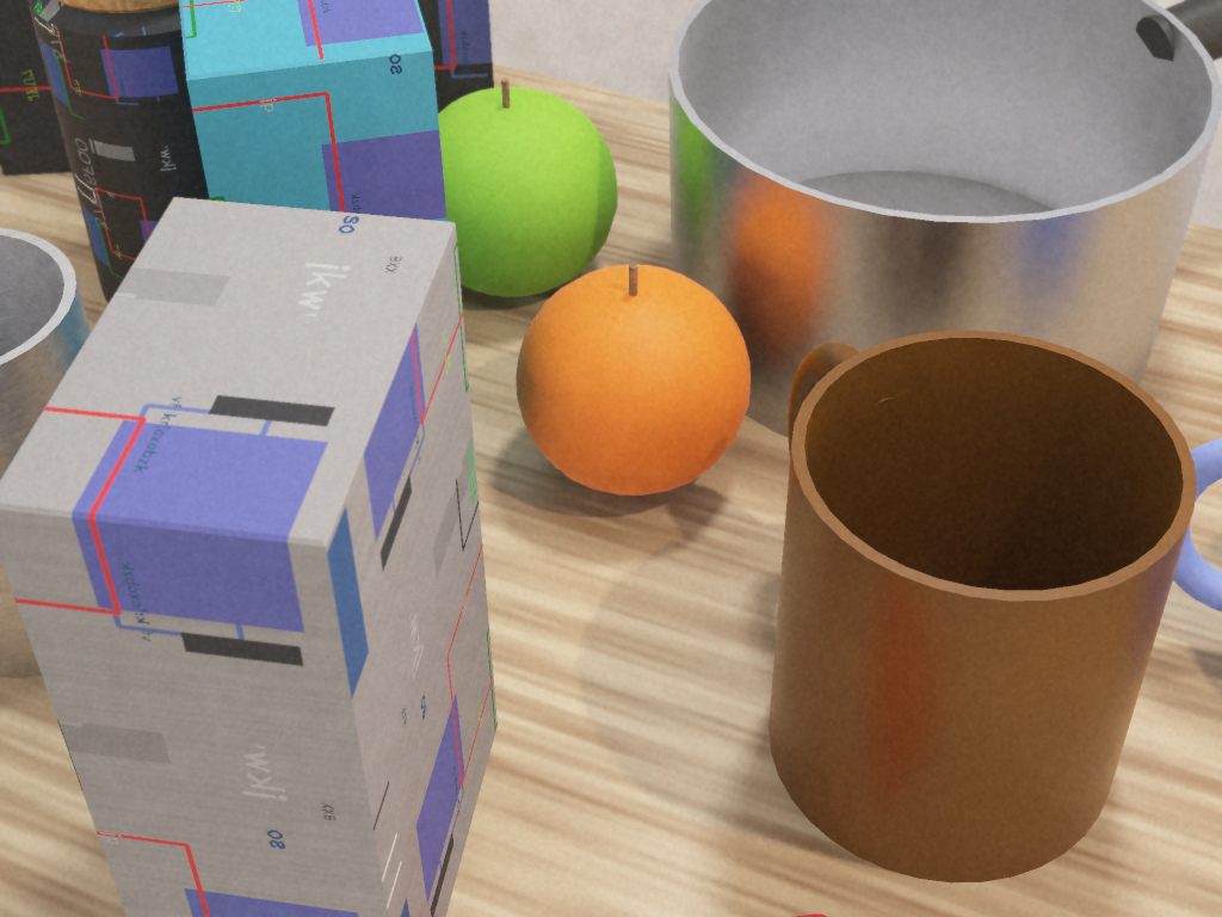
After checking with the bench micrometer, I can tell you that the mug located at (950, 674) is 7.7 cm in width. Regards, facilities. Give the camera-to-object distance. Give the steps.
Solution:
True span ≈ 7.7 cm (your figure)
Endpoints: (779, 594), (1160, 618)
Apparent span = √((1160 - 779)² + (618 - 594)²) = 382 px
Focal length ≈ 1760 px
Distance from the camera = focal length · true span / apparent span = 1760 · 7.7 / 382 = 35.5 cm
